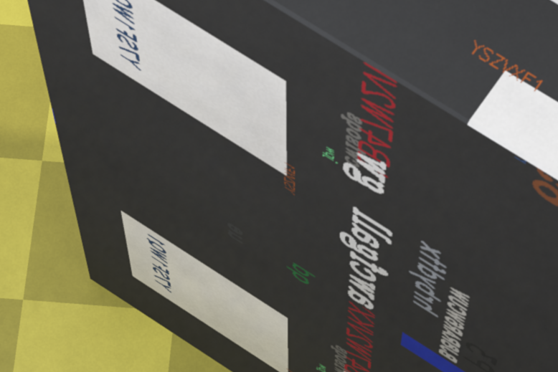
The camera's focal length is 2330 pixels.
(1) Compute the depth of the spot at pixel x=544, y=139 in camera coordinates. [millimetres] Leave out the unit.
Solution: 481
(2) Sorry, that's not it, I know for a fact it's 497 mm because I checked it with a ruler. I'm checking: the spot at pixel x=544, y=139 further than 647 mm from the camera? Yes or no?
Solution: no
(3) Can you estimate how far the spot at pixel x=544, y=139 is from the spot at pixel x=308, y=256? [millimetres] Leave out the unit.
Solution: 148
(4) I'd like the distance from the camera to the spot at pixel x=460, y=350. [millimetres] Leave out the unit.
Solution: 621
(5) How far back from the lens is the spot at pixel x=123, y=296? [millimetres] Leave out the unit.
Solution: 783
